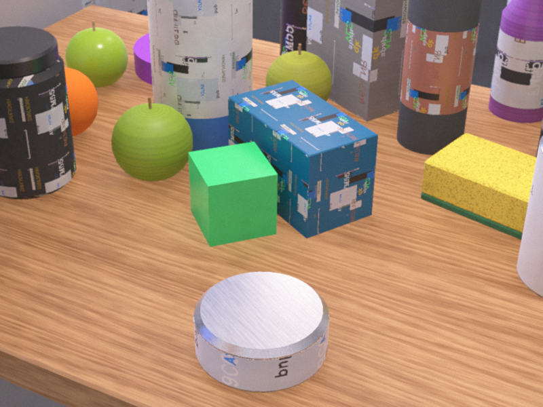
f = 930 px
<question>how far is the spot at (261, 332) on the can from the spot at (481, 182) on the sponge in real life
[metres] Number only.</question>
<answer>0.24</answer>
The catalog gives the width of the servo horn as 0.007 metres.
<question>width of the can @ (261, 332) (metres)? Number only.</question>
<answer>0.08</answer>
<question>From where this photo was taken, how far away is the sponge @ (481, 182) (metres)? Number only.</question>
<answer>0.72</answer>
